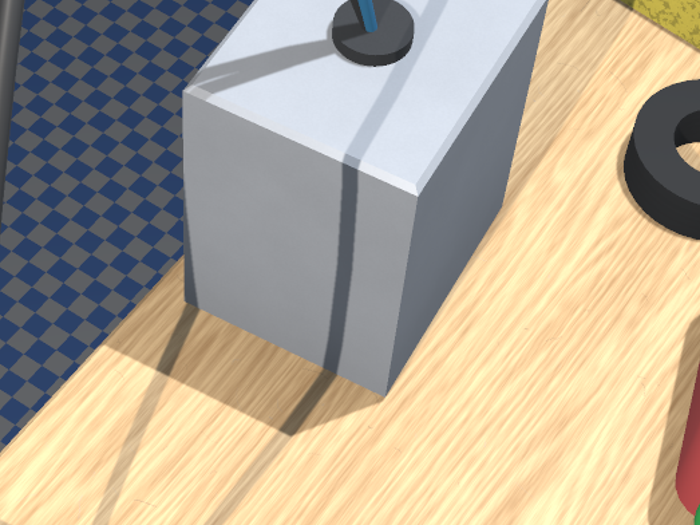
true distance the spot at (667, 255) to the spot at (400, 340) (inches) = 4.7
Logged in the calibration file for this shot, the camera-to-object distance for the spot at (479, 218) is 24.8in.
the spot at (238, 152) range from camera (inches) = 21.6
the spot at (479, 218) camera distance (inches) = 24.8
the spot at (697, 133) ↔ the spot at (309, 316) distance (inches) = 7.1
